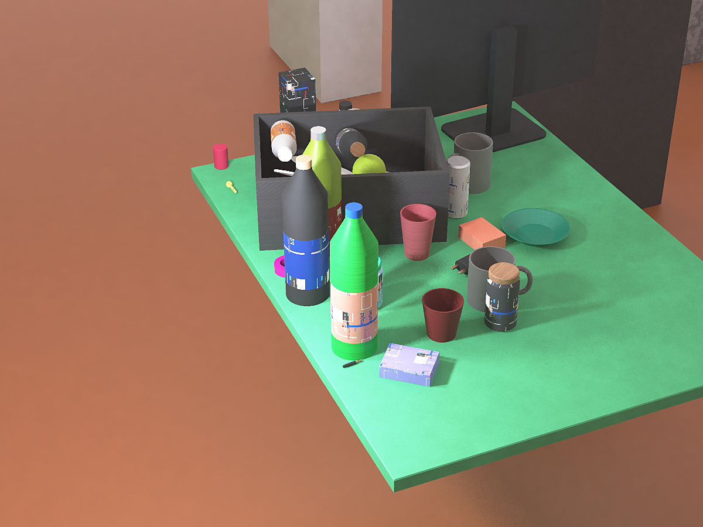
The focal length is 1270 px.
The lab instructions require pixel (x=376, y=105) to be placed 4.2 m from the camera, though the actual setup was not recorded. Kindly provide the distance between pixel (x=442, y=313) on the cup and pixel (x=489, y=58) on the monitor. approximately 0.86 m
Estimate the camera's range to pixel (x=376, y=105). approximately 4.83 m
